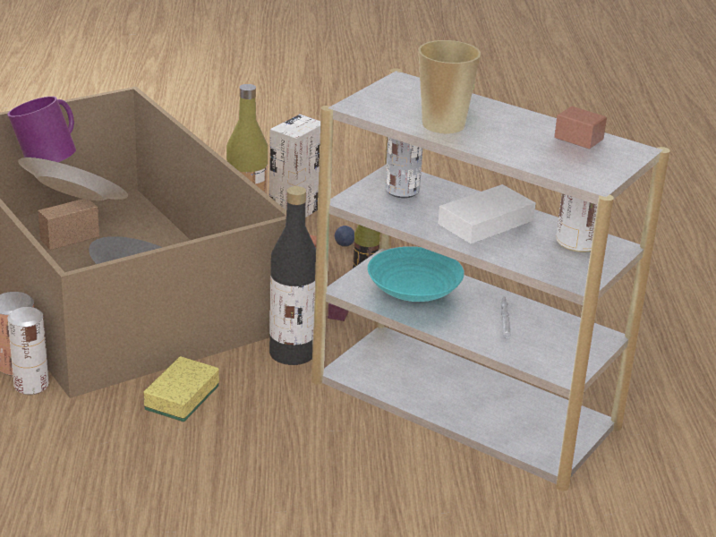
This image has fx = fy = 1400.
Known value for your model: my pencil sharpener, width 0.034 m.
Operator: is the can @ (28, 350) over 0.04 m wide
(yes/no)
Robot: Yes.
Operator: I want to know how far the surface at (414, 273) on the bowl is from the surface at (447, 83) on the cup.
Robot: 0.41 m.
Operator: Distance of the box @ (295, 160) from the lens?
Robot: 2.64 m.
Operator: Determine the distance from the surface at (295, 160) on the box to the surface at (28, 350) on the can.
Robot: 0.71 m.
